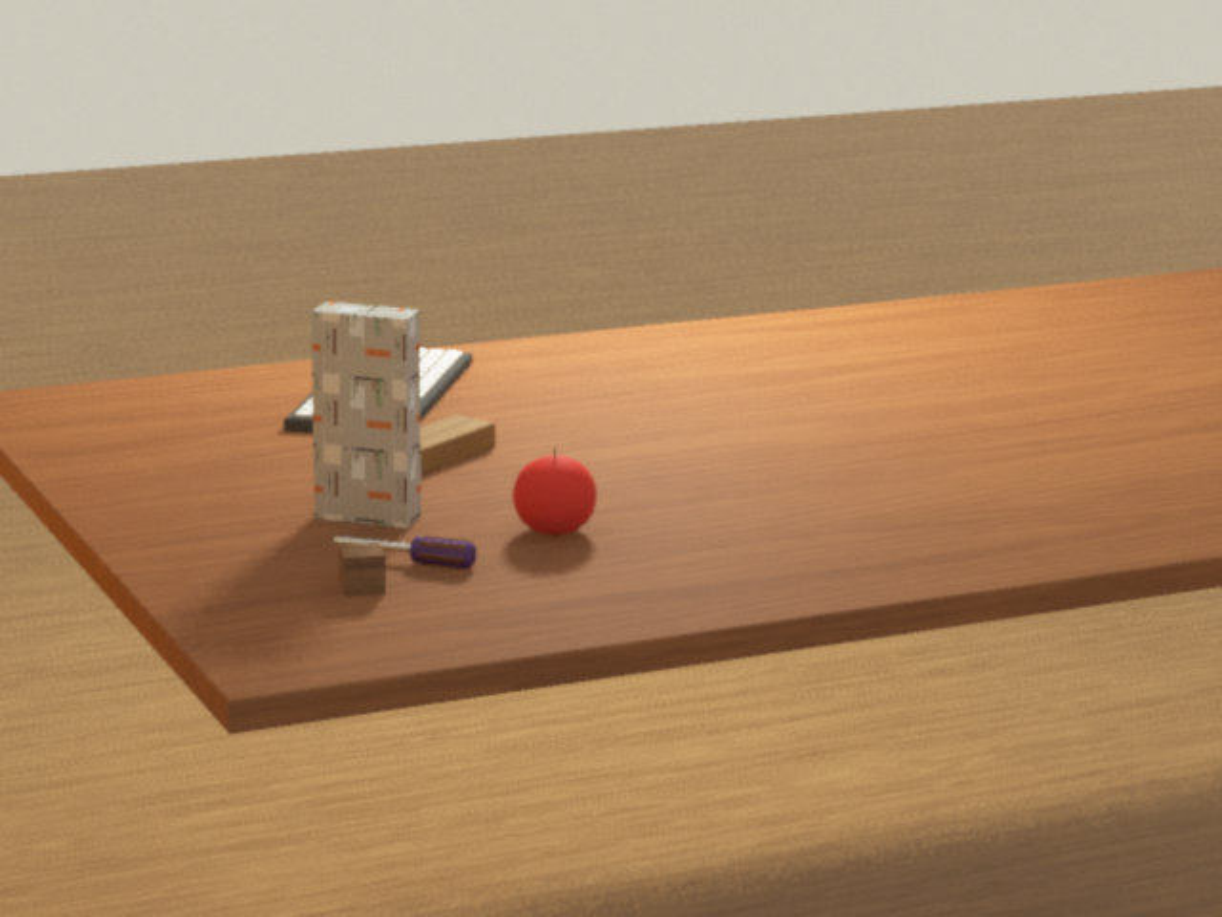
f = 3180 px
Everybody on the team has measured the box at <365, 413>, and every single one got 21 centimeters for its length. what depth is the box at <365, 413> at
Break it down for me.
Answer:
Physical span = 21.0 cm, as given
Edges: (365, 306), (365, 522)
Span in the image = 522 - 306 = 216 px
Depth = focal length * physical span / span in the image = 3180 * 21.0 / 216 = 309.2 cm
